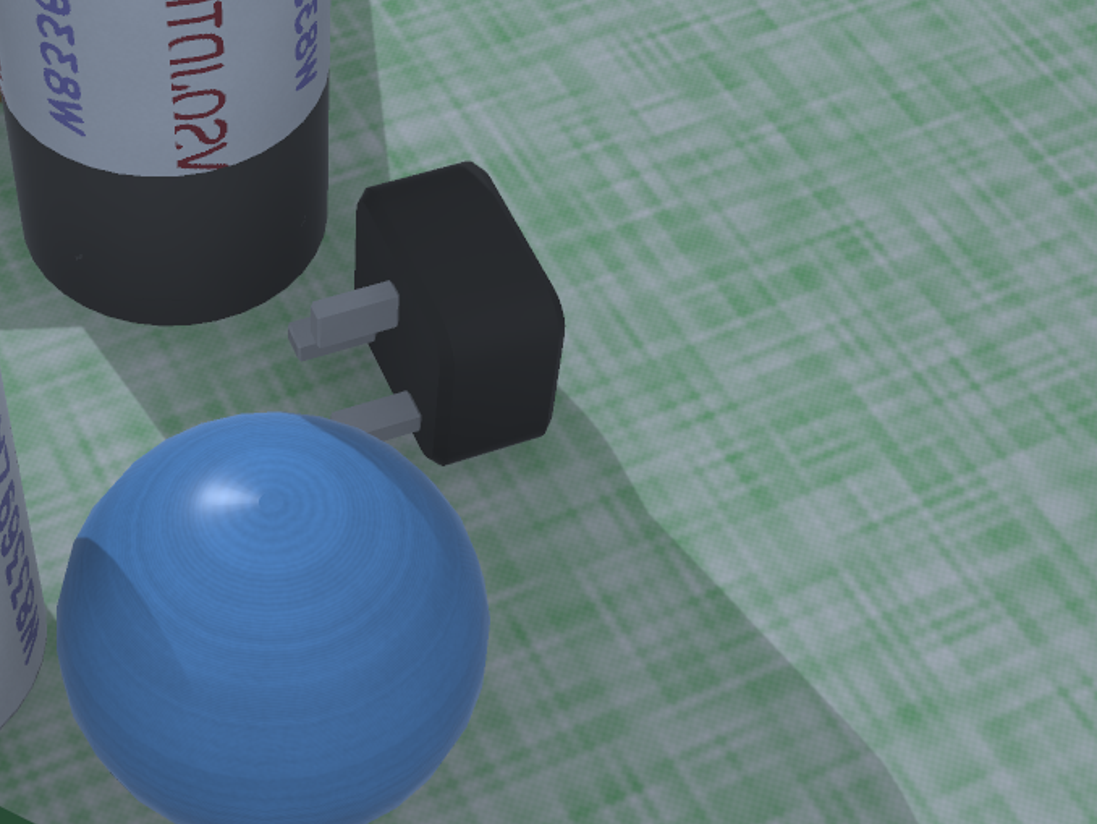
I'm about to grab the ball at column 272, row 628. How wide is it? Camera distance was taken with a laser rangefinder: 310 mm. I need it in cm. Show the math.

Distance ≈ 31.0 cm, as given
Edges: (120, 782), (425, 476)
Size in pixels = √((425 - 120)² + (782 - 476)²) = 432 px
Focal length ≈ 2110 px
True size = distance × size in pixels / focal length = 31.0 × 432 / 2110 = 6.3 cm
